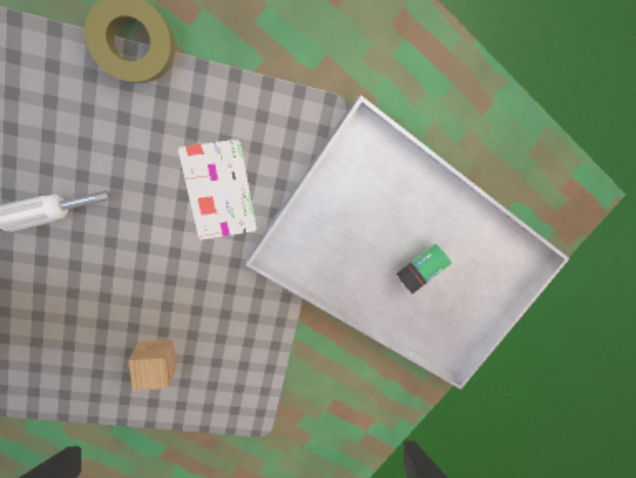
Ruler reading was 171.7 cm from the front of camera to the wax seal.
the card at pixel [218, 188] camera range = 38.5 cm
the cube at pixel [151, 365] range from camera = 39.5 cm
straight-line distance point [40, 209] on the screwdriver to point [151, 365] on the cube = 16.5 cm
